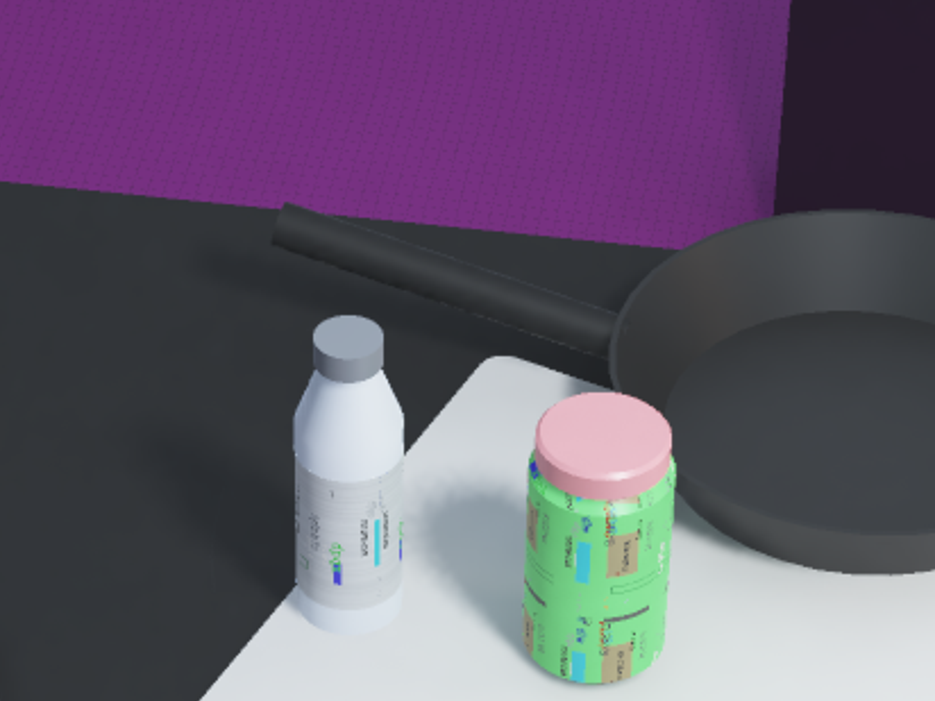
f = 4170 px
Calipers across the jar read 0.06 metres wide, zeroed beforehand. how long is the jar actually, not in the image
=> 0.13 metres.
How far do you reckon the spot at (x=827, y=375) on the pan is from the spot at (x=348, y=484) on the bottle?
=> 0.3 metres.
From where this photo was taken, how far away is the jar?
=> 1.74 metres.
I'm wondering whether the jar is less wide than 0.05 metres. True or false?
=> False.
